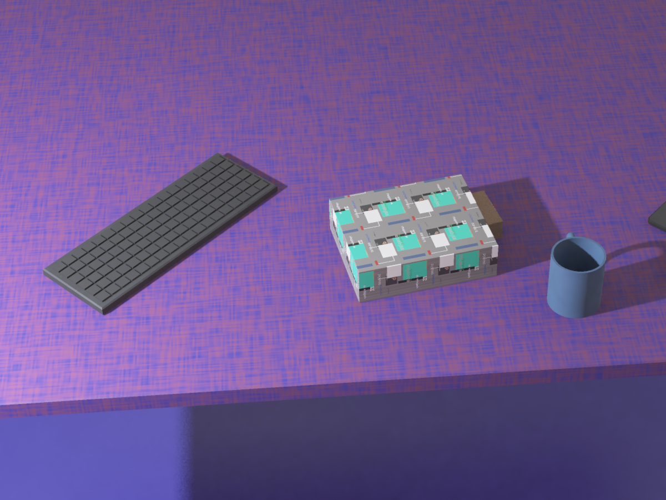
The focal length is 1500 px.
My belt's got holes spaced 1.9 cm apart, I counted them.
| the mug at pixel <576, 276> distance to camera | 203 cm. |
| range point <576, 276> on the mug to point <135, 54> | 96 cm. |
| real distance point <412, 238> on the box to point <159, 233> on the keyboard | 38 cm. |
